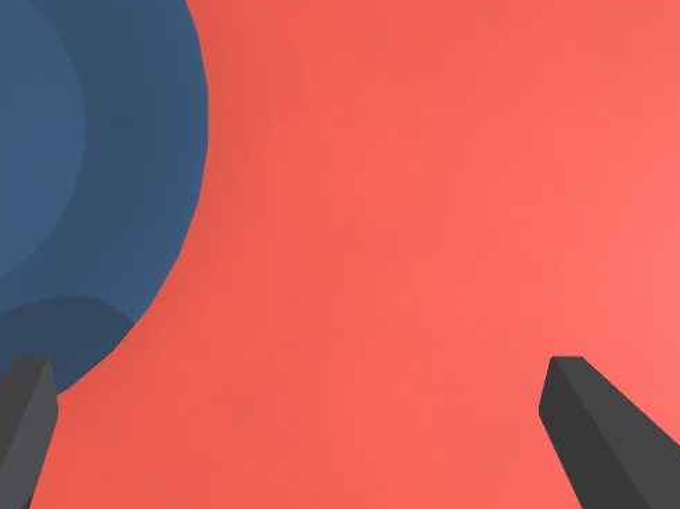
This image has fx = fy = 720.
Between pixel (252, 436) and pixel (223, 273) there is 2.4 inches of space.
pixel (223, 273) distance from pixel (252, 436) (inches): 2.4
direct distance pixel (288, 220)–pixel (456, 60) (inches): 3.4
